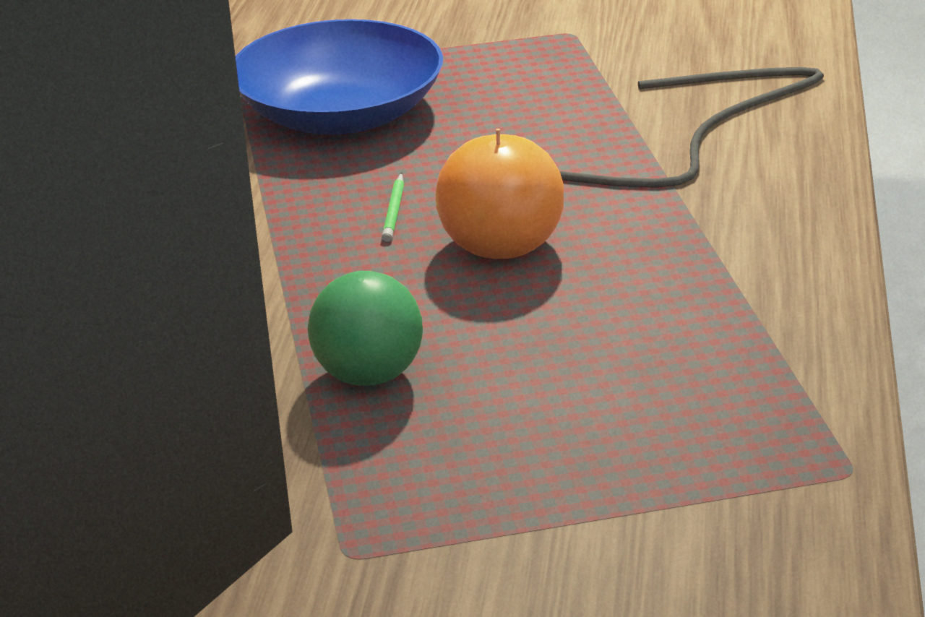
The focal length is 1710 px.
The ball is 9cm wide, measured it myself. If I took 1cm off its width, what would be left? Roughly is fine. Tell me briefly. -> That comes to 8cm.
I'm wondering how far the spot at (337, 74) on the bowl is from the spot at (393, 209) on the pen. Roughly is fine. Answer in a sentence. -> The direct distance between the spot at (393, 209) on the pen and the spot at (337, 74) on the bowl works out to 30cm.
